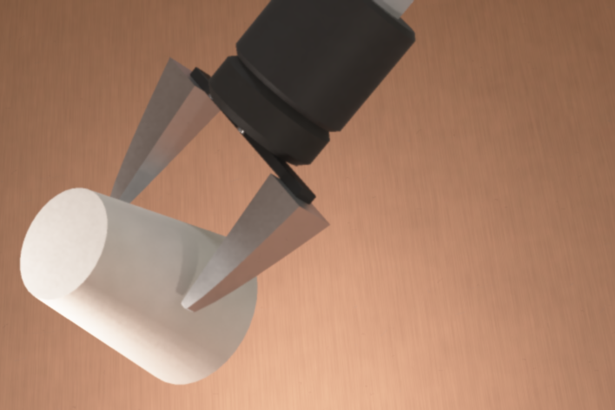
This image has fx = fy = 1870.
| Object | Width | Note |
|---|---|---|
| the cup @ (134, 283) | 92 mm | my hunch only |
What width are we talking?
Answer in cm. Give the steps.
Distance ≈ 99.0 cm
Opposite edges: (99, 339), (177, 220)
Span in the image = sqrt((177 - 99)^2 + (339 - 220)^2) = 142 px
Real span = distance * span in the image / focal length = 99.0 * 142 / 1870 = 7.5 cm
